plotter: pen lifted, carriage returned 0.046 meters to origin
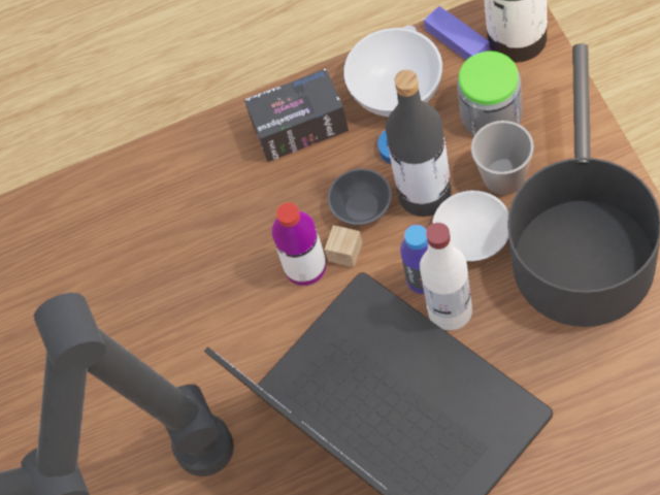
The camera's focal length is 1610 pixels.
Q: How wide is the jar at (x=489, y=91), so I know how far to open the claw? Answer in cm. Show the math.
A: Depth ~ 225.5 cm
Edge pixels: (458, 96), (519, 89)
Apparent size = sqrt((519 - 458)**2 + (96 - 89)**2) = 61 px
Actual size = depth * apparent size / focal length = 225.5 * 61 / 1610 = 8.5 cm
